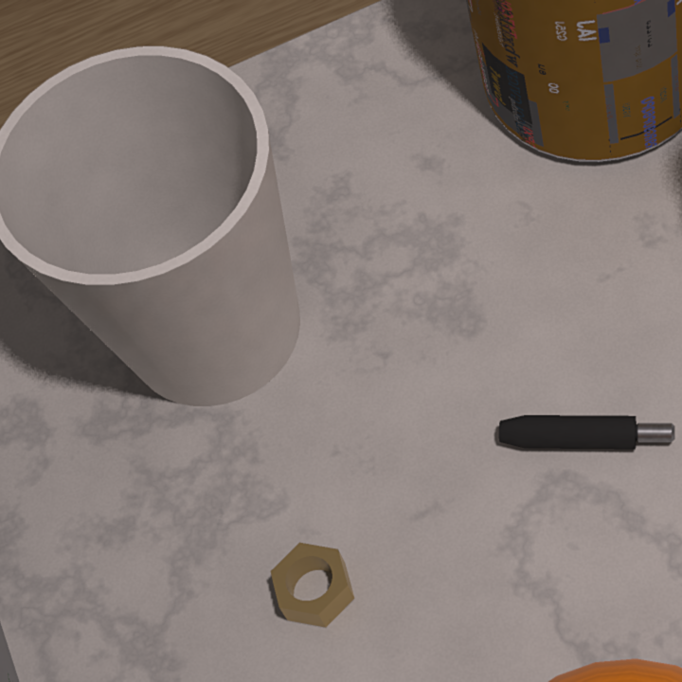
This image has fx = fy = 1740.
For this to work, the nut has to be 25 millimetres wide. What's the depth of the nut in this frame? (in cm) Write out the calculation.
Physical span ~ 2.0 cm
Opposite edges: (276, 594), (348, 575)
Apparent span = sqrt((348 - 276)**2 + (594 - 575)**2) = 74 px
Distance from the camera = focal length * physical span / apparent span = 1740 * 2.0 / 74 = 47.0 cm
